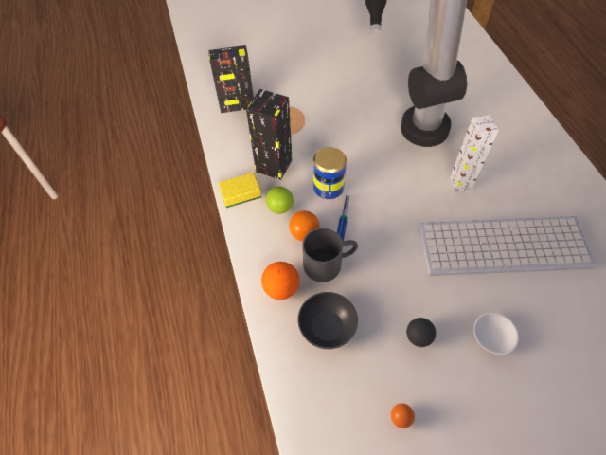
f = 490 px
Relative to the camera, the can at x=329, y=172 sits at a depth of 108 centimeters.
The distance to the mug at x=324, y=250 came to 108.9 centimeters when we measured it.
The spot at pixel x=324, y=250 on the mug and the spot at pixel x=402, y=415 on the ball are 38.2 centimeters apart.
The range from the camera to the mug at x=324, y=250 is 108.9 centimeters.
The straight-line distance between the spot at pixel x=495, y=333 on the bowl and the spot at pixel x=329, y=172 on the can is 47.7 centimeters.
